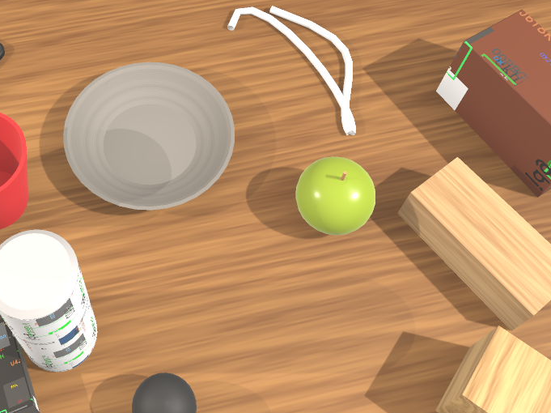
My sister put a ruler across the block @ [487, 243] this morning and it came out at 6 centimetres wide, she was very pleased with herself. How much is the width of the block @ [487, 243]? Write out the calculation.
True size ≈ 6.0 cm (as stated)
Answer: 6.0 cm
